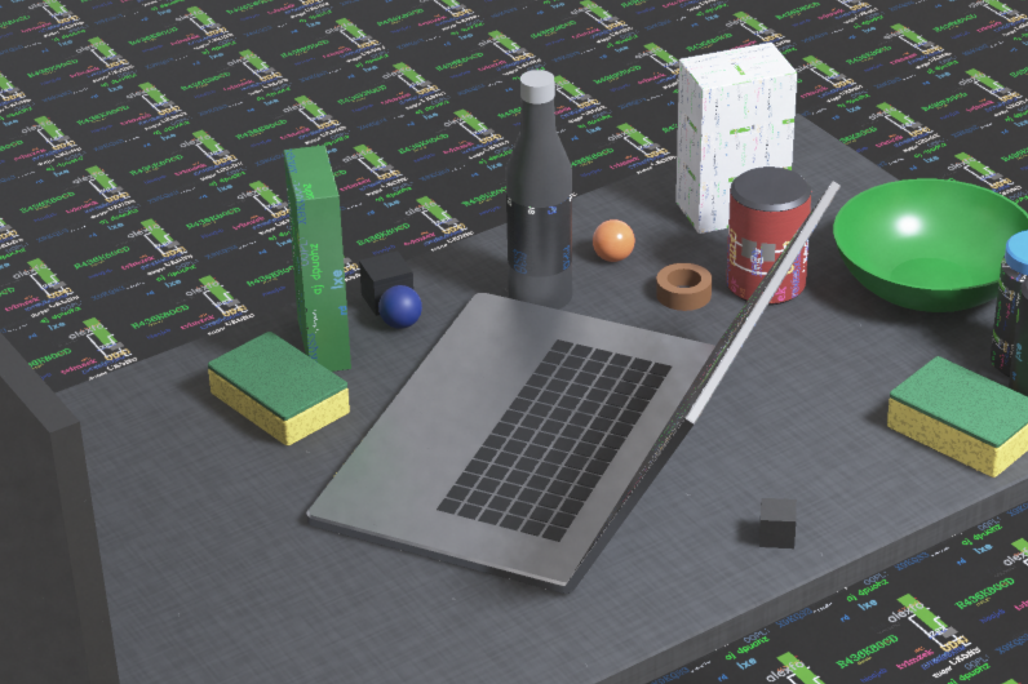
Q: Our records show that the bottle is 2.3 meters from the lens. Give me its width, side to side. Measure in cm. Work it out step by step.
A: Depth = 230.0 cm (your figure)
Edges: (506, 189), (571, 189)
Apparent size = 571 - 506 = 65 px
Focal length ≈ 2580 px
Physical size = depth * apparent size / focal length = 230.0 * 65 / 2580 = 5.8 cm
